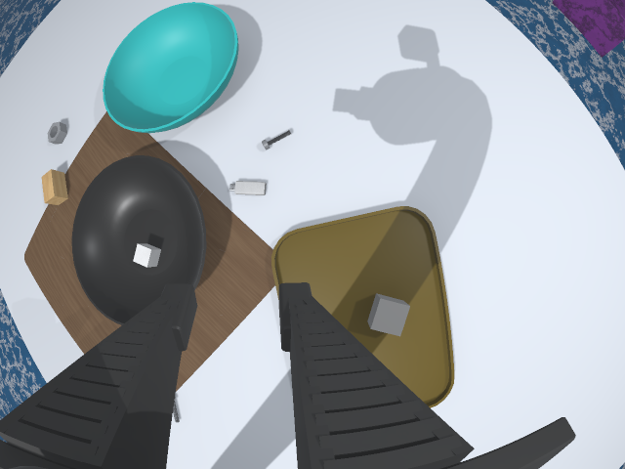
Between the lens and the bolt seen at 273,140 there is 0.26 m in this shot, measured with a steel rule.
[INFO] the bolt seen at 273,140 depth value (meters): 0.26
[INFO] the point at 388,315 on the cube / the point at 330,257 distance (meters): 0.07
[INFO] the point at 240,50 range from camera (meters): 0.27
